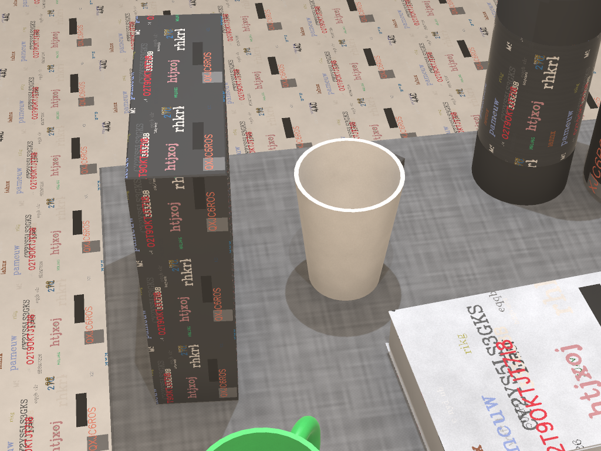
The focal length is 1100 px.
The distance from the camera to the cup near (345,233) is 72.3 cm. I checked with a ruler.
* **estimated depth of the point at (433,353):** 70.5 cm.
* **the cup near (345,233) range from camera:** 72.3 cm.
